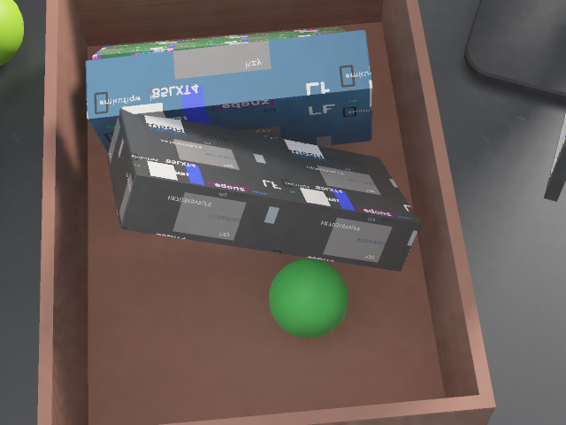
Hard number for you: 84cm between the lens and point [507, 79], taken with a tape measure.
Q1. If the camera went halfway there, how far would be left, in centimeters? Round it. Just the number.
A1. 42

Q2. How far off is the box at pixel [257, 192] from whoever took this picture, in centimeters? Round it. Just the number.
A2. 62

